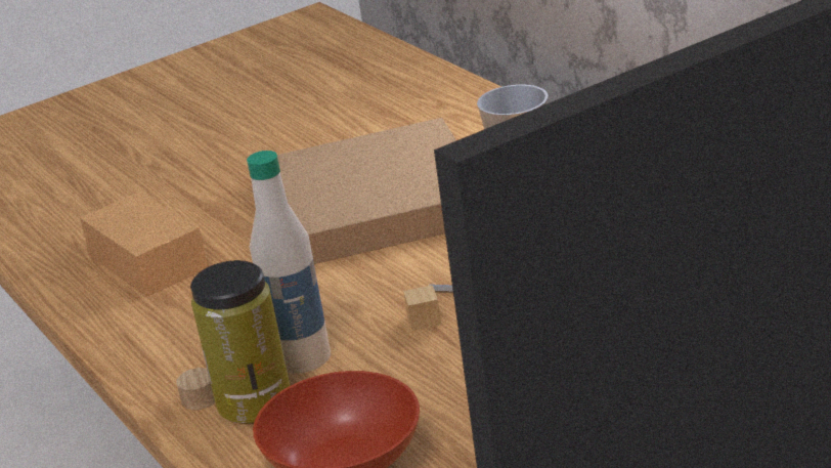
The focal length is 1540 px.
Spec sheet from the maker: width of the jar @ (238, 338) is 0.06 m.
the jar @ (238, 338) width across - 0.06 m
